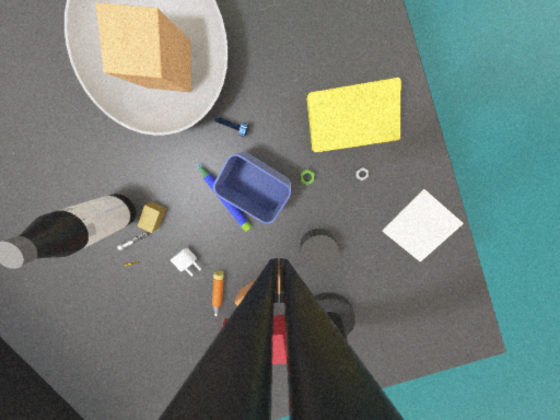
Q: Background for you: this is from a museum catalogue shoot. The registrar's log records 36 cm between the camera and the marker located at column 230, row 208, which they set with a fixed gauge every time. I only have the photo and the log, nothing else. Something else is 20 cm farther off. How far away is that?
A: 56 cm
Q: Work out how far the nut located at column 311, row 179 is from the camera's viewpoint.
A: 34.4 cm
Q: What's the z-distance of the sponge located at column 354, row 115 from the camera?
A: 29.4 cm
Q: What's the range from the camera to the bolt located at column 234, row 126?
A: 32.5 cm
